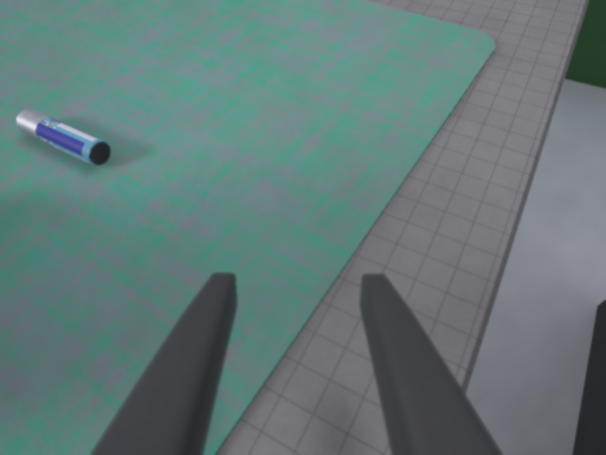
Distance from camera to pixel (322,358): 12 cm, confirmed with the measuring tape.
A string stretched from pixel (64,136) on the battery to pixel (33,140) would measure 2.5 cm.
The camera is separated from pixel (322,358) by 12 cm.
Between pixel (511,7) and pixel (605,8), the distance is 122.6 cm.
